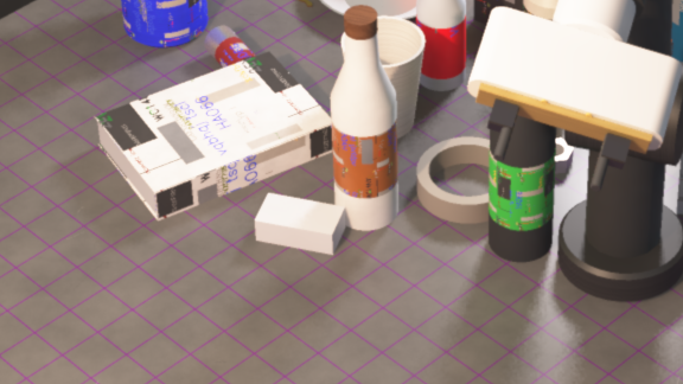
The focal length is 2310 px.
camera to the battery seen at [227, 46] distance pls 2.3 m.
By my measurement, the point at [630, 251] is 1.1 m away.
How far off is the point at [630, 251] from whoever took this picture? 1.1 m.
